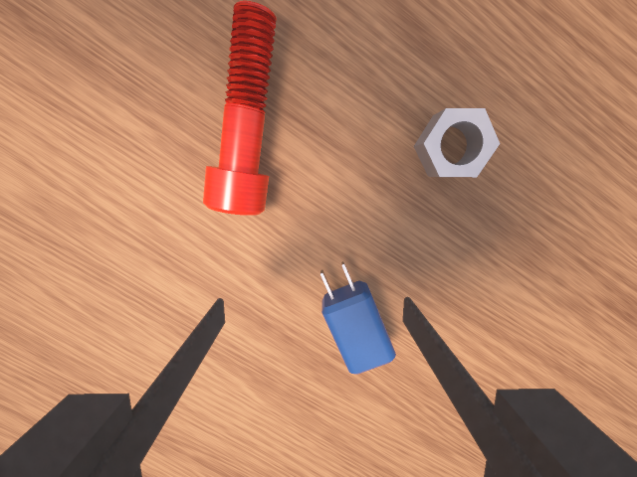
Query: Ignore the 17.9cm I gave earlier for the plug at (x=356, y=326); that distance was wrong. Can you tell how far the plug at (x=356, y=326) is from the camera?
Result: 15.8cm, roughly.
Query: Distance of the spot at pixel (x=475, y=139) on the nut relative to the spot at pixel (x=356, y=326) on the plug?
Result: About 11.5cm.
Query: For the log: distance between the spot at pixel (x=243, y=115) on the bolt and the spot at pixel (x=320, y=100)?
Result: About 4.5cm.
